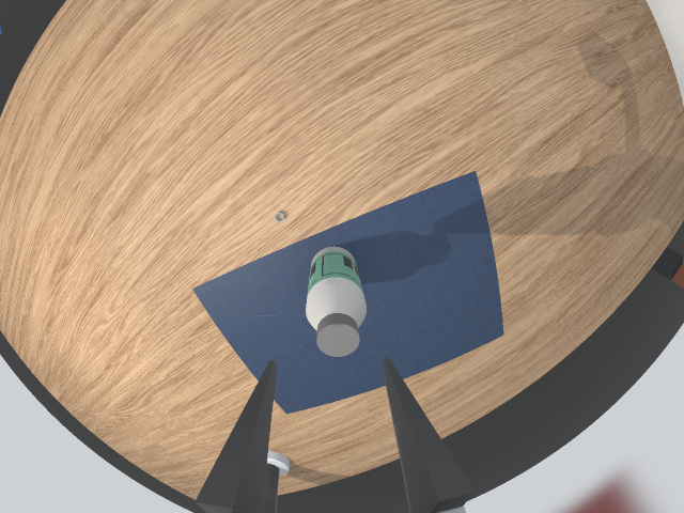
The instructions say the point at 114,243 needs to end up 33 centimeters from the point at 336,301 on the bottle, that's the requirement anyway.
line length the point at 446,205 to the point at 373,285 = 12.2 centimeters
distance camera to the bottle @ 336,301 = 20.7 centimeters
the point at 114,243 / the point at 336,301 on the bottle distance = 30.3 centimeters
